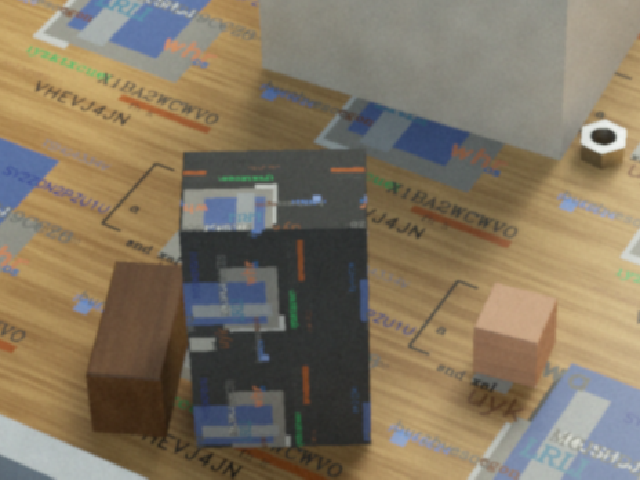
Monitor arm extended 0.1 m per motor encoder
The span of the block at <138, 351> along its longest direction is 0.1 m.
